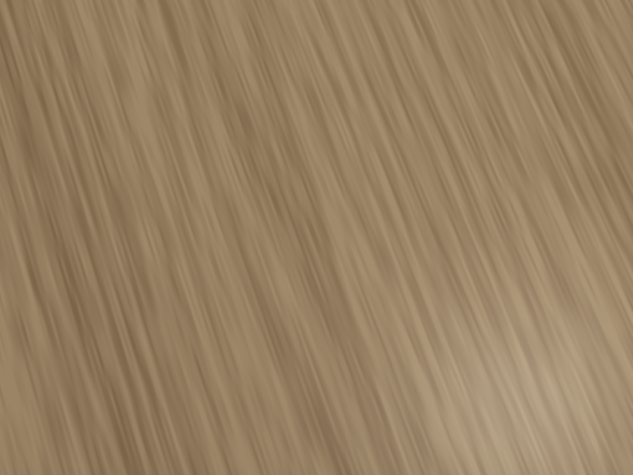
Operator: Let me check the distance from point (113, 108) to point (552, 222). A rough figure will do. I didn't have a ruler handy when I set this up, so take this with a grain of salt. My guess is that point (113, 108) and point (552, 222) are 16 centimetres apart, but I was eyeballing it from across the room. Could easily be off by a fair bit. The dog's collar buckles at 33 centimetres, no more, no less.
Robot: 12 centimetres
